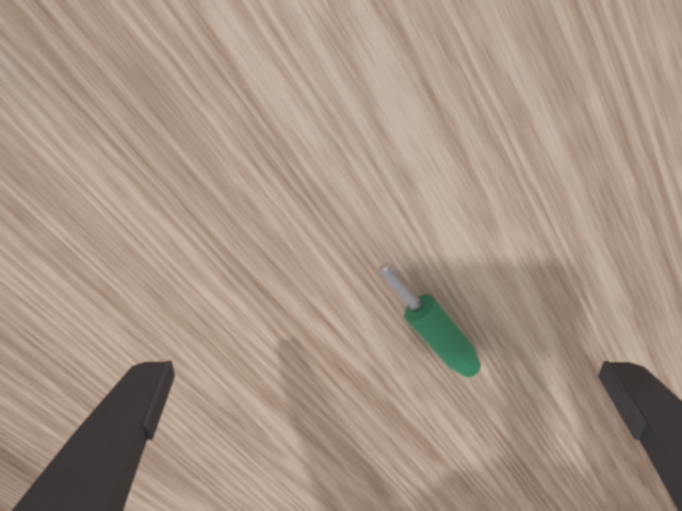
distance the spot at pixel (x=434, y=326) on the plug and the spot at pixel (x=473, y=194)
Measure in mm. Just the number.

39

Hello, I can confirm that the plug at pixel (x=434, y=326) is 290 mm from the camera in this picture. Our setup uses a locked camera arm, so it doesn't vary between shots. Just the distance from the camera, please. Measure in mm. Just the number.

290

